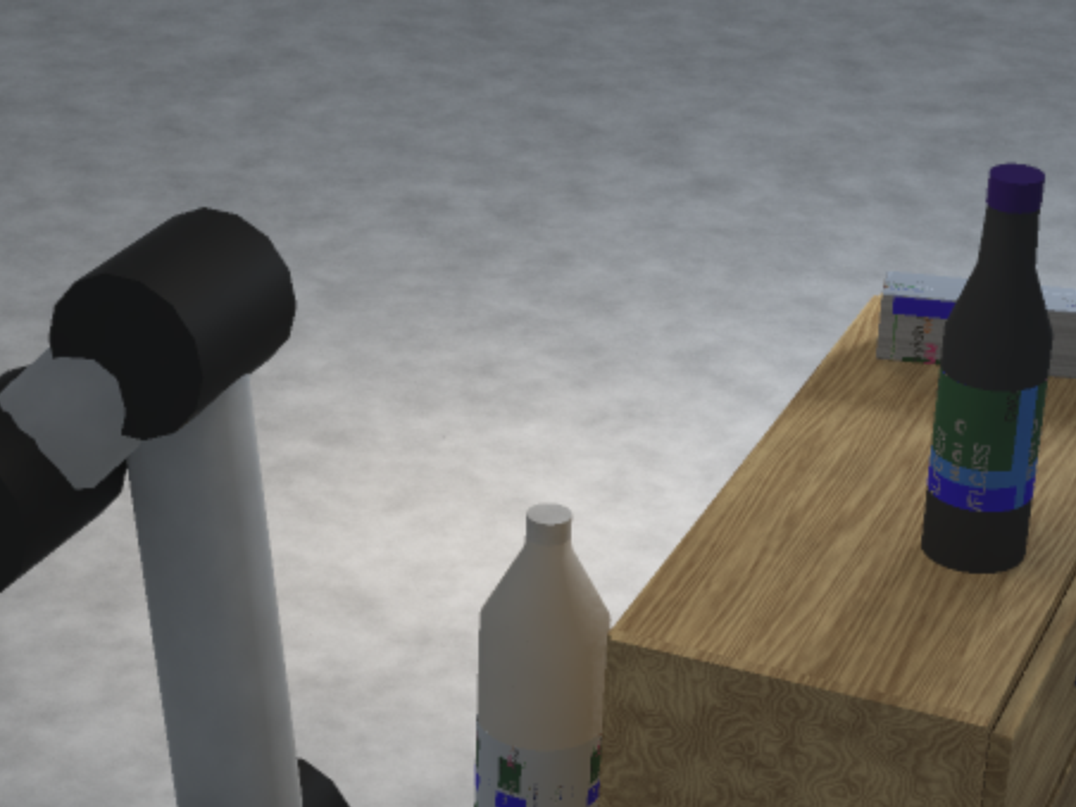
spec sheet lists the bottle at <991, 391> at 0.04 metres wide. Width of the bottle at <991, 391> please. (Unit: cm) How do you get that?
Physical size ≈ 4.0 cm (your figure)
No estimate is needed, so the answer is 4.0 cm.
